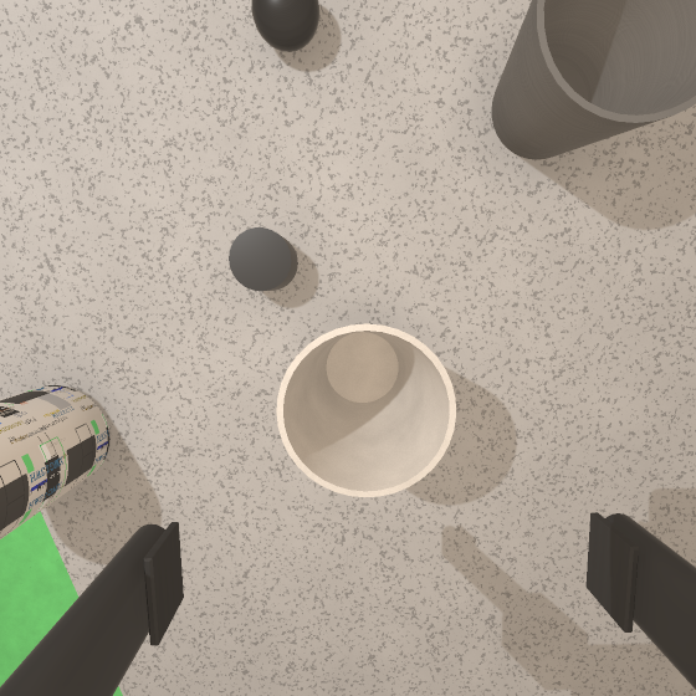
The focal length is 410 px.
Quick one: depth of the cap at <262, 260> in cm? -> 25.4 centimeters.
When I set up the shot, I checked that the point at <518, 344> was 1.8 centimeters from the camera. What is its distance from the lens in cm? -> Roughly 28.9 centimeters. The 1.8 centimeters figure must have the wrong number or unit.
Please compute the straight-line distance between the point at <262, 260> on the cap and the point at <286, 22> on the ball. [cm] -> 13.2 centimeters.
